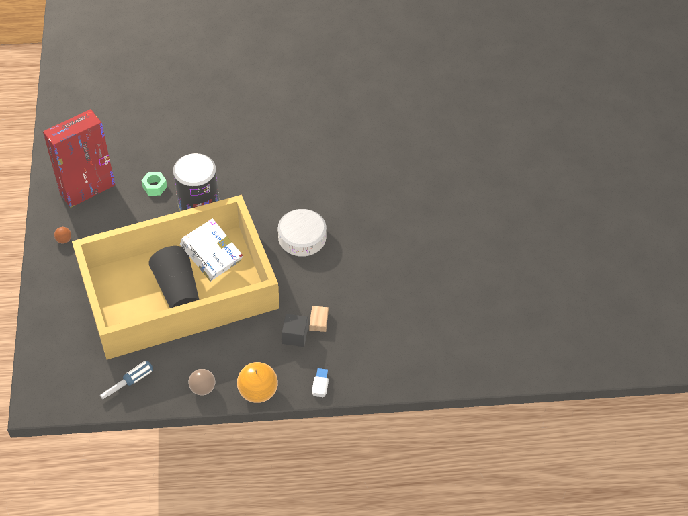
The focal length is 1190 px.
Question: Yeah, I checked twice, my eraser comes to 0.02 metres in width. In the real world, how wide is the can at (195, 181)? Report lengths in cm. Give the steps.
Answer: Depth ≈ 206.1 cm
Edge pixels: (175, 184), (216, 177)
Size in the image = √((216 - 175)² + (184 - 177)²) = 42 px
Physical size = depth × size in the image / focal length = 206.1 × 42 / 1190 = 7.3 cm
